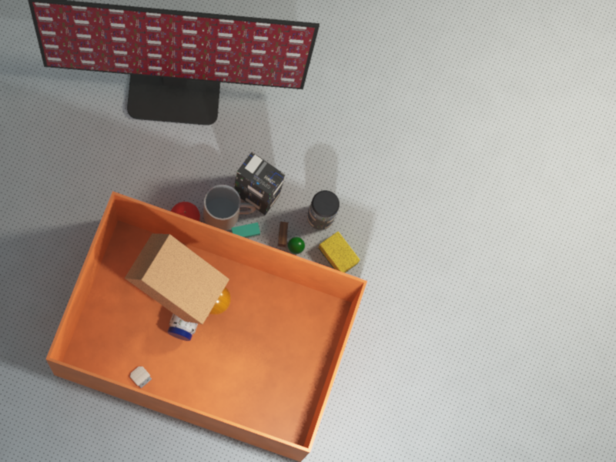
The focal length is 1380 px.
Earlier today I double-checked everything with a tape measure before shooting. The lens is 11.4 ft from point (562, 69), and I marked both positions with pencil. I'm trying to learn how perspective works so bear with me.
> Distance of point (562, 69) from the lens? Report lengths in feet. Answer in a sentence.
The depth is 11.4 ft.
